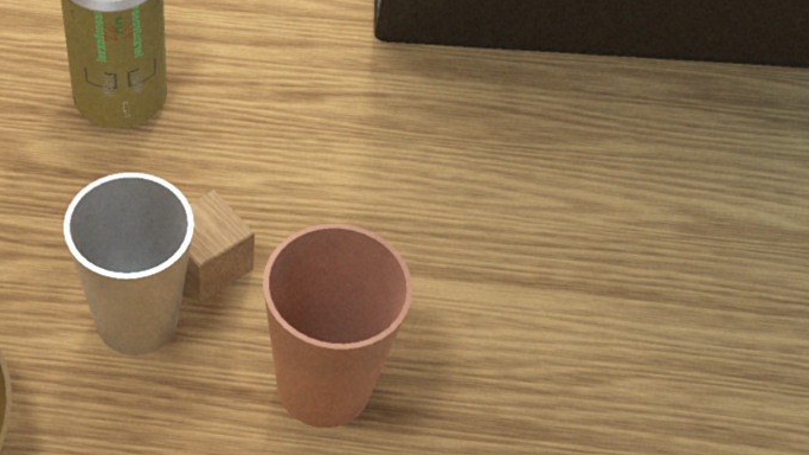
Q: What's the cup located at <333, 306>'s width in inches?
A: 2.9 inches.
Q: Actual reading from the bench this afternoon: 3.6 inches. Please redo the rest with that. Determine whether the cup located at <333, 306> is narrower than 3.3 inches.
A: No.
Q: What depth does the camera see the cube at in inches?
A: 40.2 inches.
